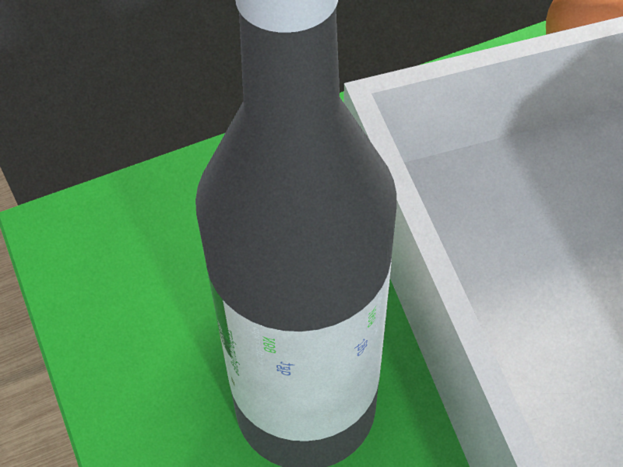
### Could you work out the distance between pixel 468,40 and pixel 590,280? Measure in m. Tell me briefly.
0.713m or so.

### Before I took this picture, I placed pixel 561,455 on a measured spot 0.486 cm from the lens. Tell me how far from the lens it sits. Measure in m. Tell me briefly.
It looks closer to 0.486m, so I'd double-check that 0.486 cm.

